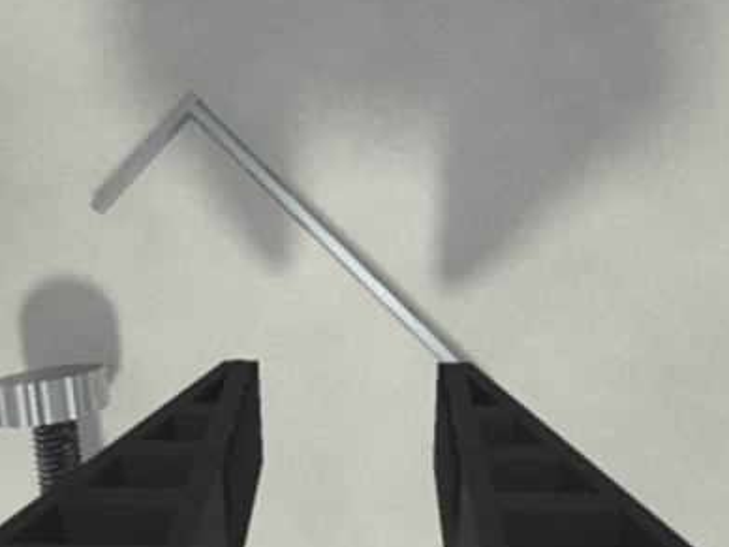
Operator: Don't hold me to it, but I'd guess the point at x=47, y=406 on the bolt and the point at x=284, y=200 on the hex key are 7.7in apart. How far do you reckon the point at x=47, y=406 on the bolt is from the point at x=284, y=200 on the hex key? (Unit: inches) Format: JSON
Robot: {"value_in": 2}
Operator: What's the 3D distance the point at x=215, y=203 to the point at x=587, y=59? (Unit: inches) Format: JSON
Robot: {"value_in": 2.7}
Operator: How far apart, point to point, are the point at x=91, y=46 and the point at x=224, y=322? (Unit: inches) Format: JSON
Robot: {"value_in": 2.2}
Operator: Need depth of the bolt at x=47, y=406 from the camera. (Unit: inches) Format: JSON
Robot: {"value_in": 5.1}
